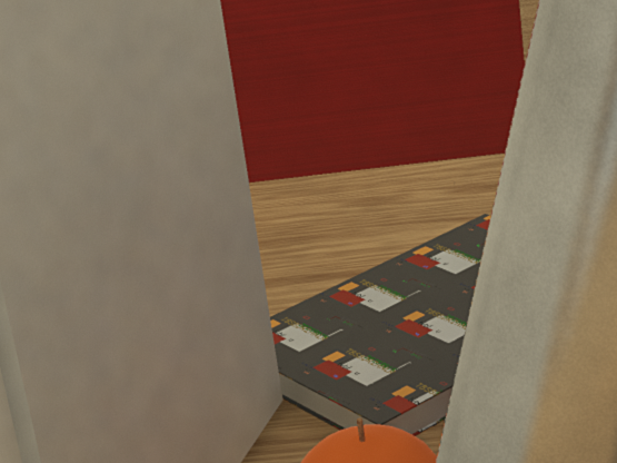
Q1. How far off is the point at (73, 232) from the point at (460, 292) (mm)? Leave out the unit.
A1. 316

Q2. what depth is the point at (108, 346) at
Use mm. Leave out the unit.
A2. 739

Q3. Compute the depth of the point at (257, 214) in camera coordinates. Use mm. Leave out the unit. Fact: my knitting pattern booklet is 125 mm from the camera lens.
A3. 1136

